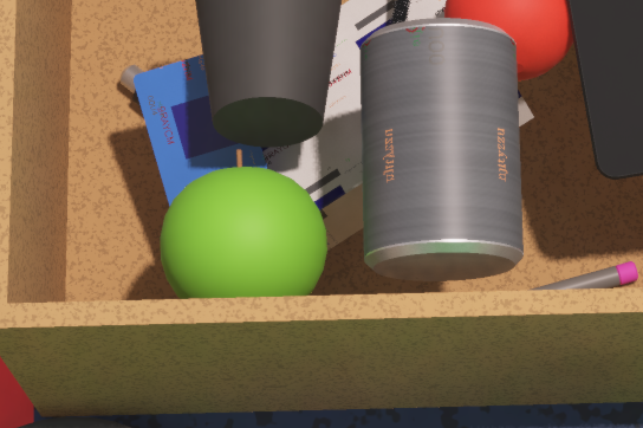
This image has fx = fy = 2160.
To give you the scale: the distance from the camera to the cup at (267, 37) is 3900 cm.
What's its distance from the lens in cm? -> 3900 cm can't be right. It looks like about 103.7 cm.
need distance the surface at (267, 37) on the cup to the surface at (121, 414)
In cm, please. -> My estimate is 22.8 cm.
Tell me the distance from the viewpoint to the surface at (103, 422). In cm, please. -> Estimated at 111.4 cm.
